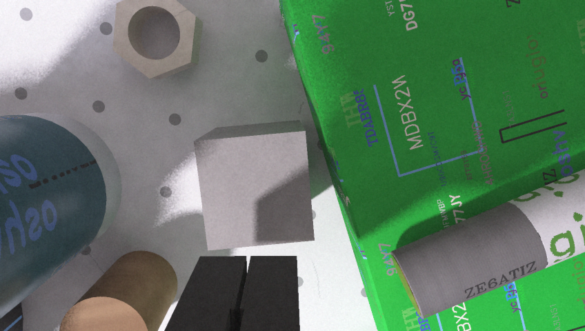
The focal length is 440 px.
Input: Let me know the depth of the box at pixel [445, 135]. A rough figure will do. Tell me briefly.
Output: Roughly 0.12 m from the viewpoint.
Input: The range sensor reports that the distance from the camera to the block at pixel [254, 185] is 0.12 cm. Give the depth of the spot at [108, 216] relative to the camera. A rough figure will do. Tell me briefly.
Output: The spot at [108, 216] sits about 0.16 m away.
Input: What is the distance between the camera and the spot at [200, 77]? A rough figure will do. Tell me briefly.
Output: It's about 0.16 m away.
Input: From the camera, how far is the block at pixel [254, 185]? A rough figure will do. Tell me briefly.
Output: It looks closer to 0.12 m, so I'd double-check that 0.12 cm.
